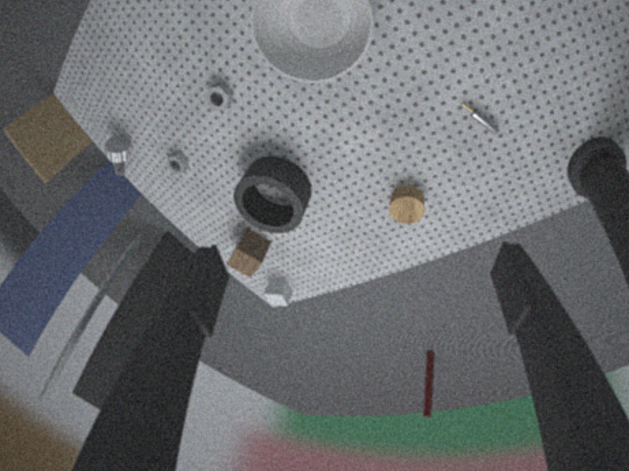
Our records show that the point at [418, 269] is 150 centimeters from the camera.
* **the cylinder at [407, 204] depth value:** 32 centimeters.
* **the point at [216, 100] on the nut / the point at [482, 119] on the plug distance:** 25 centimeters.
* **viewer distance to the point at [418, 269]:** 150 centimeters.
